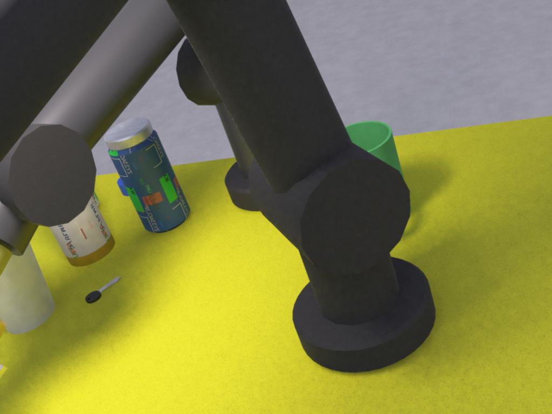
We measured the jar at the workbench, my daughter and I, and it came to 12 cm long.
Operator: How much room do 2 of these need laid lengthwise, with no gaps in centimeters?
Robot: That would be 24 cm.
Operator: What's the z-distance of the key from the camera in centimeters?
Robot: That's 70 cm.
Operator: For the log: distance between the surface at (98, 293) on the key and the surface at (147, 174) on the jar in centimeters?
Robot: Straight line: 12.5 cm.
